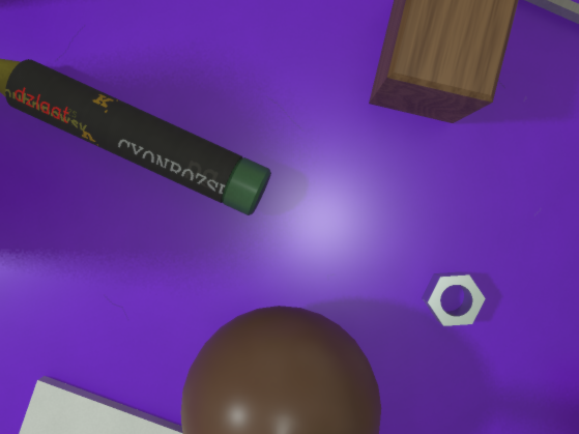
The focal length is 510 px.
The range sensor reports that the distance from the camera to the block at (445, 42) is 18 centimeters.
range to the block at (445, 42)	18 centimeters.
